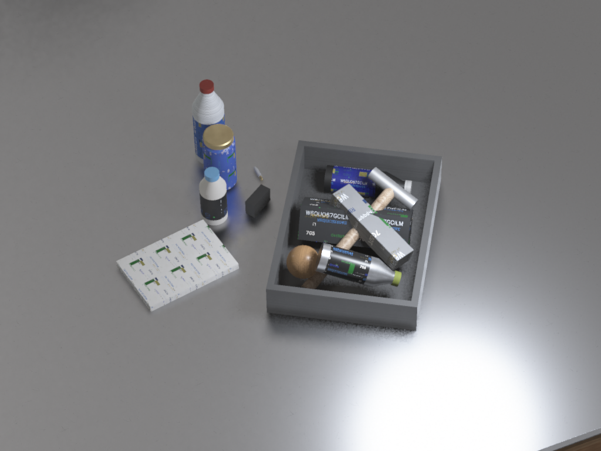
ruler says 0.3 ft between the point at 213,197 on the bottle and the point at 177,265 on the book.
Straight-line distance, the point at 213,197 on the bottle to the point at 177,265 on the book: 0.3 ft.
